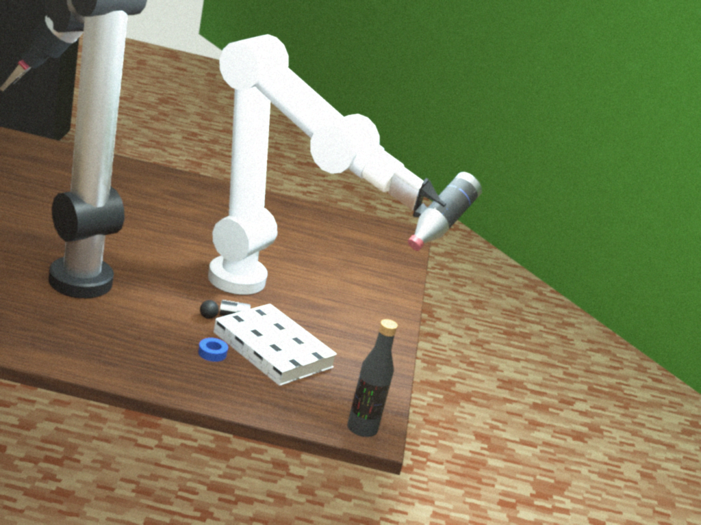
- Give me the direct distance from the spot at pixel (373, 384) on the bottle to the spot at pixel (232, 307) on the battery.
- Around 0.45 metres, point to point.
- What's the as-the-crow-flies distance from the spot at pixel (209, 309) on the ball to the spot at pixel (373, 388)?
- Around 0.46 metres, point to point.
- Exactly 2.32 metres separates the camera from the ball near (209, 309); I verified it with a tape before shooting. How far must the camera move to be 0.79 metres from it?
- It works out to 1.53 metres.
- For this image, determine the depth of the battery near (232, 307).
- The depth is 2.35 metres.
